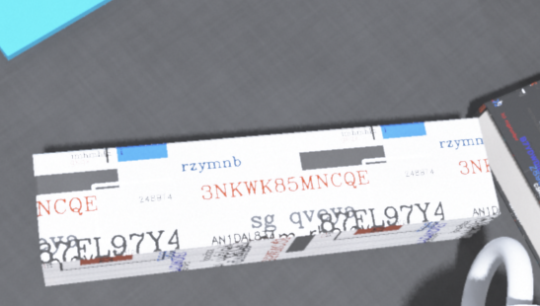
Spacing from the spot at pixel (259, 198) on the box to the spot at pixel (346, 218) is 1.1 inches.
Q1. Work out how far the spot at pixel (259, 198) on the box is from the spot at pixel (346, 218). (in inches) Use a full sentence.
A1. The segment joining the spot at pixel (259, 198) on the box and the spot at pixel (346, 218) has a length of 1.1 inches.

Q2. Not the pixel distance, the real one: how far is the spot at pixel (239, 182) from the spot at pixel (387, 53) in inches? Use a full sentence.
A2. Between the spot at pixel (239, 182) and the spot at pixel (387, 53), the distance is 3.6 inches.

